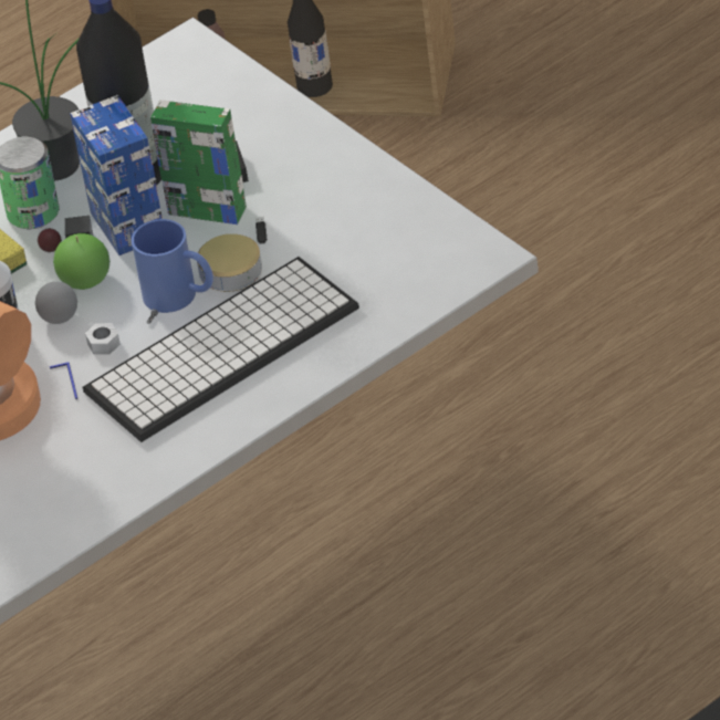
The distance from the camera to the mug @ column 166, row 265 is 5 m.
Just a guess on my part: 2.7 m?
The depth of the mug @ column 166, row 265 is 5 m.
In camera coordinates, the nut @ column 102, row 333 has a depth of 5 m.
